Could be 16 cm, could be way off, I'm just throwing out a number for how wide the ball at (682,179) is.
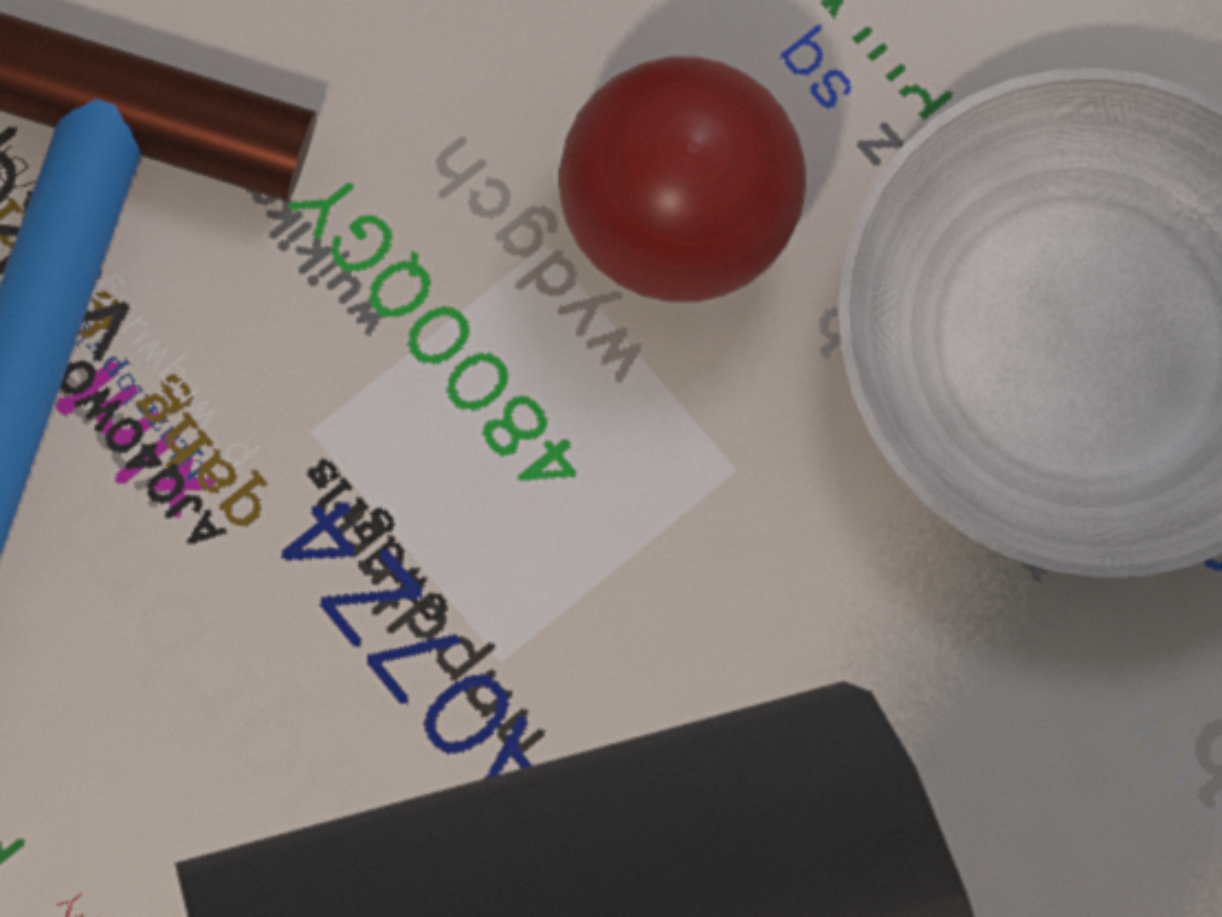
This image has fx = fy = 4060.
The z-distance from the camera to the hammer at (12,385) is 109 cm.
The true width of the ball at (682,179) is 7 cm.
